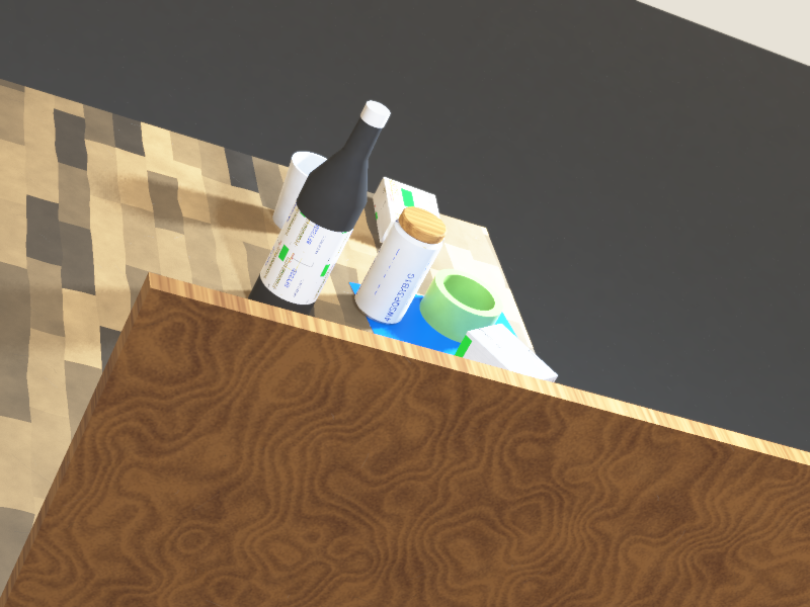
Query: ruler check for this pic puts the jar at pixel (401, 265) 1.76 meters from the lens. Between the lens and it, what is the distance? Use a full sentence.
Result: The z-distance from the camera to the jar at pixel (401, 265) is 1.76 meters.
